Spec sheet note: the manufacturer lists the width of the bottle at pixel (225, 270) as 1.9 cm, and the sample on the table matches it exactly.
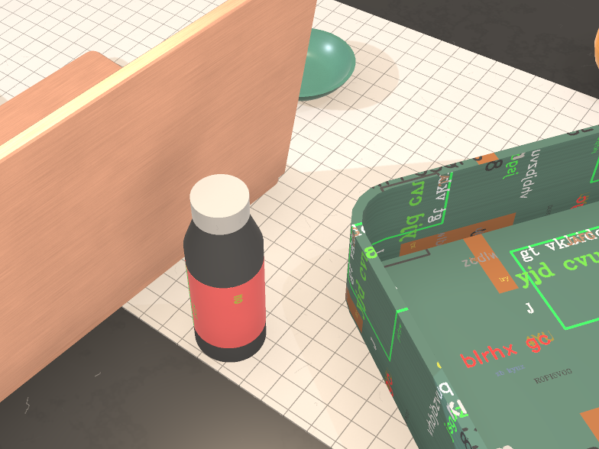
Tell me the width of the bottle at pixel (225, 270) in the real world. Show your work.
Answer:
Actual span ≈ 1.9 cm (given)
So the width is 1.9 cm.
